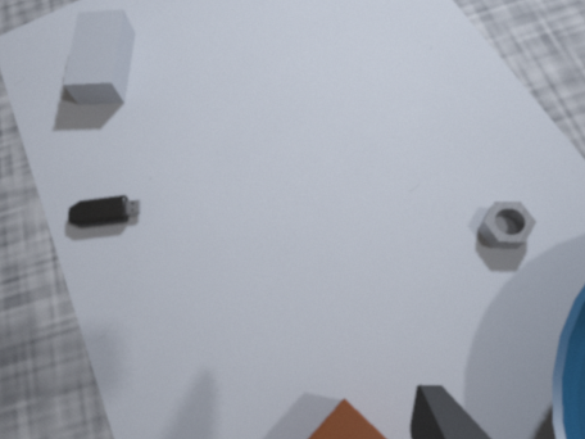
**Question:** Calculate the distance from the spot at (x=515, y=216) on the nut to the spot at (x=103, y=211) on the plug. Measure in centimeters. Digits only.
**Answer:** 19.9

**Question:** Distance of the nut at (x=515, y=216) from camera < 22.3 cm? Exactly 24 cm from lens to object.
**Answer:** no

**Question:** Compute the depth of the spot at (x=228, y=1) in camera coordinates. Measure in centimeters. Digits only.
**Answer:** 30.6

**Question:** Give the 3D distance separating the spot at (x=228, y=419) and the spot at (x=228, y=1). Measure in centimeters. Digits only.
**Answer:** 24.2

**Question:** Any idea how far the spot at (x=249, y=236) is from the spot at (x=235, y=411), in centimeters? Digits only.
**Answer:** 8.4

